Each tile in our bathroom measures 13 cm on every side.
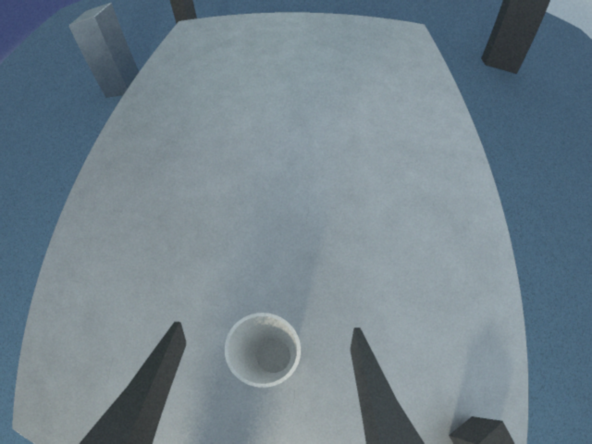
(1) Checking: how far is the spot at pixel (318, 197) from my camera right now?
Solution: 43.4 cm
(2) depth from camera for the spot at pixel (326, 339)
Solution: 34 cm
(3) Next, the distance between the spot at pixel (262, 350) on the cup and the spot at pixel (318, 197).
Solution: 22.3 cm
